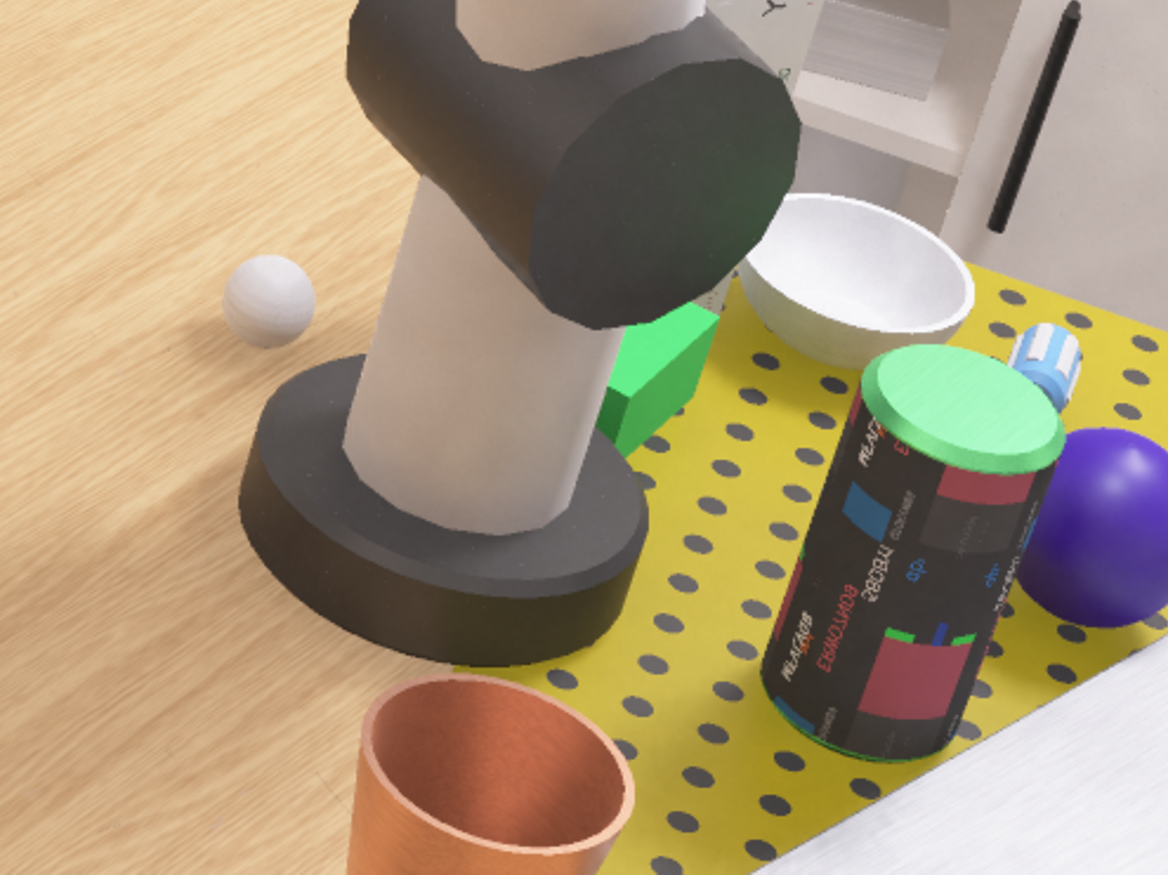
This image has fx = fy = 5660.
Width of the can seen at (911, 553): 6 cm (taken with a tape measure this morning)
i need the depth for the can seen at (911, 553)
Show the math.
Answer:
Physical span ≈ 6.0 cm (as stated)
Edges: (813, 519), (1009, 588)
Span in pixels = √((1009 - 813)² + (588 - 519)²) = 208 px
Distance from the camera = focal length · physical span / span in pixels = 5660 · 6.0 / 208 = 163.3 cm
